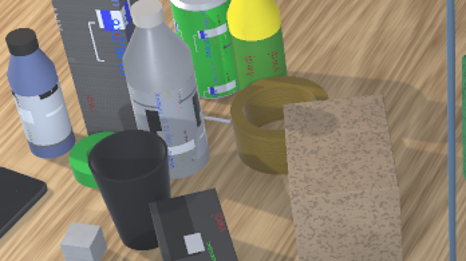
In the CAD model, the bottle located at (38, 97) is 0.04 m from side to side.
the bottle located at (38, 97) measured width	0.04 m
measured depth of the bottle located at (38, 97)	1.15 m
